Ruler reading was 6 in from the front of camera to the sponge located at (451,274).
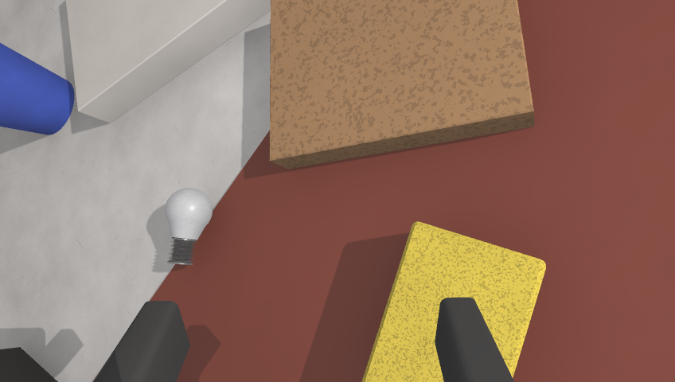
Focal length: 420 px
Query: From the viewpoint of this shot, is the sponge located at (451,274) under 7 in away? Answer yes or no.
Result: yes
